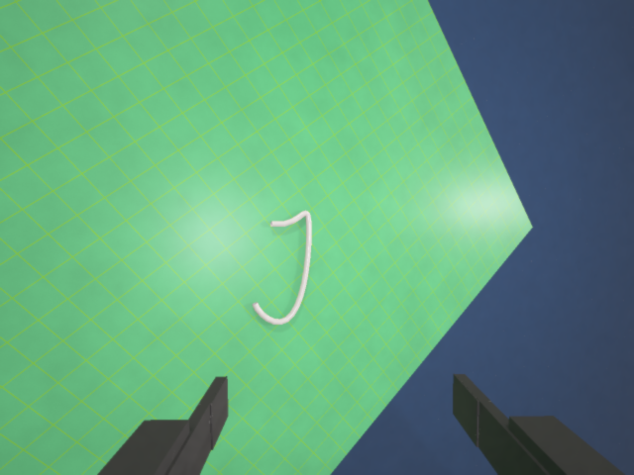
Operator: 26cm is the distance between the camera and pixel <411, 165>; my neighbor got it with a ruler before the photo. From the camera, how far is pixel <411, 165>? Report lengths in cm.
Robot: 26cm
